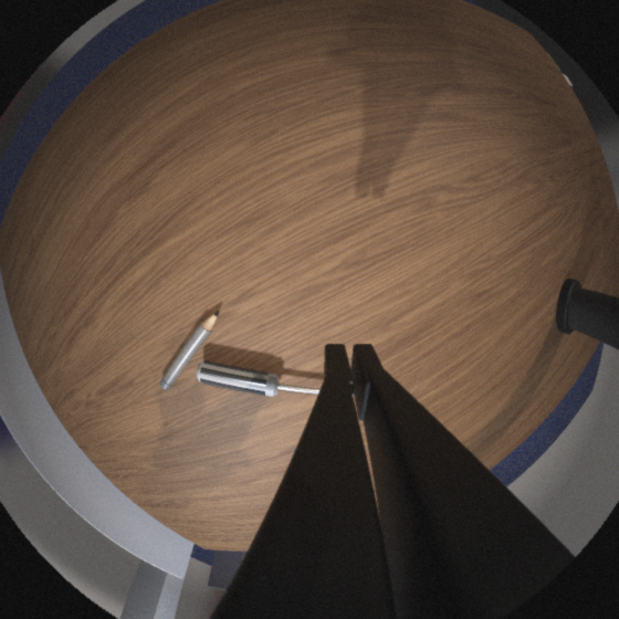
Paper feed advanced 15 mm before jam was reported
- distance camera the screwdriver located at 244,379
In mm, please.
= 172
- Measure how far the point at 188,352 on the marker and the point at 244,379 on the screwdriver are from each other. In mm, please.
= 55
